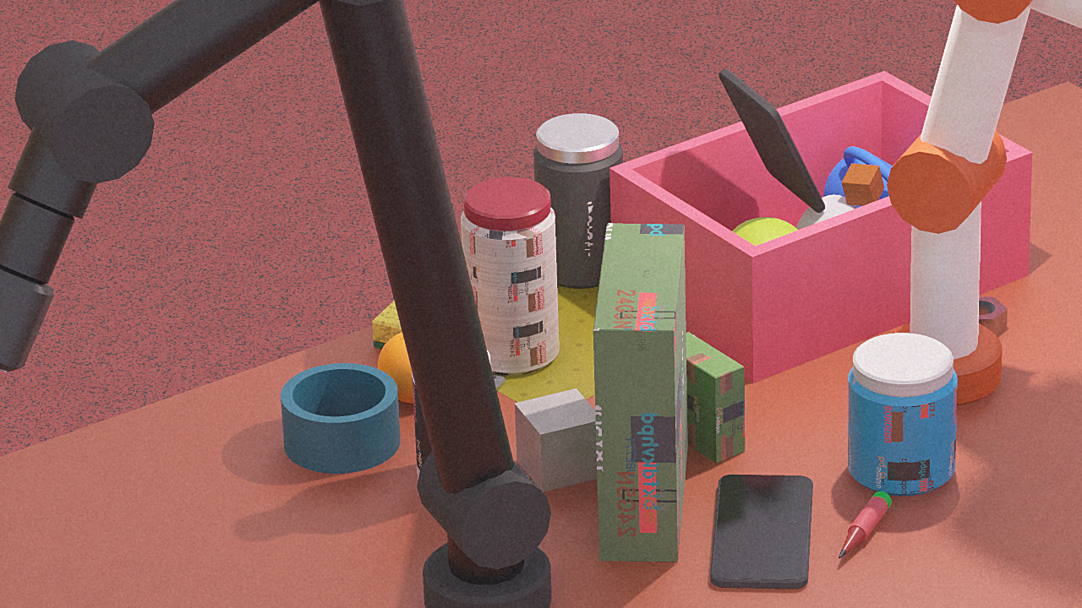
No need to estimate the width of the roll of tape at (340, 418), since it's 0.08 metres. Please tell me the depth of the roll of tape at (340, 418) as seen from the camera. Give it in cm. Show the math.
True size ≈ 8.0 cm, as given
Edge pixels: (282, 421), (398, 415)
Apparent size = √((398 - 282)² + (421 - 415)²) = 116 px
Focal length ≈ 4240 px
Depth = focal length · true size / apparent size = 4240 · 8.0 / 116 = 292.4 cm
